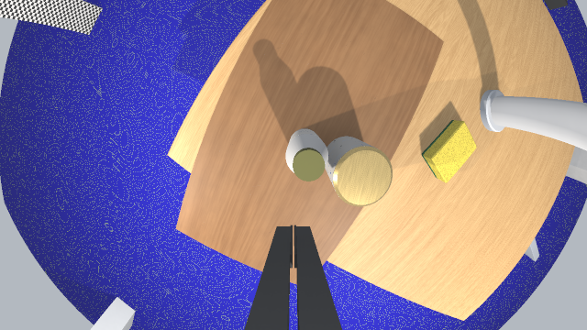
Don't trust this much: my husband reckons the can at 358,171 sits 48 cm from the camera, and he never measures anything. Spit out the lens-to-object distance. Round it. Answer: 23 cm
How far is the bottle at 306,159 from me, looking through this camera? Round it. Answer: 20 cm
